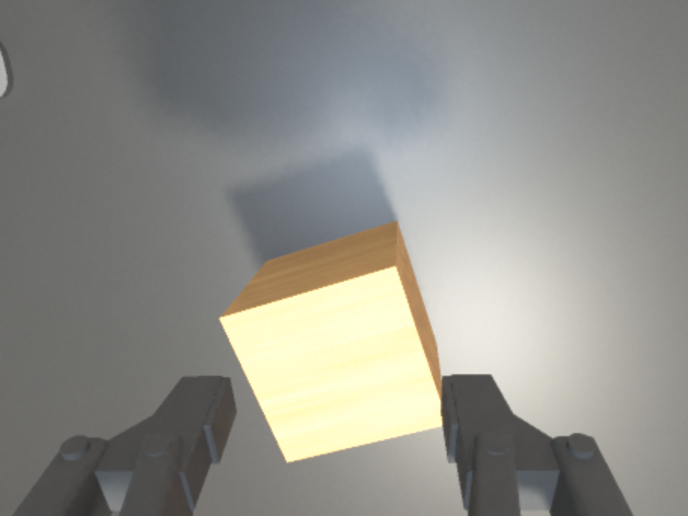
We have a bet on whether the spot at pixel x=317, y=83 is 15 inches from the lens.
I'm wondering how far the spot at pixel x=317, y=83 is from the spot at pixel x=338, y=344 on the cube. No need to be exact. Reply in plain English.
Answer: The segment joining the spot at pixel x=338, y=344 on the cube and the spot at pixel x=317, y=83 has a length of 4 inches.
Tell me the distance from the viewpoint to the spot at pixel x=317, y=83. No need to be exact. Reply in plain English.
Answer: The camera sees the spot at pixel x=317, y=83 at a depth of 7 inches.
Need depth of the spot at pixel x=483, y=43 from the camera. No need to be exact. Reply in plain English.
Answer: Seen from the camera, the spot at pixel x=483, y=43 lies at a depth of 7 inches.
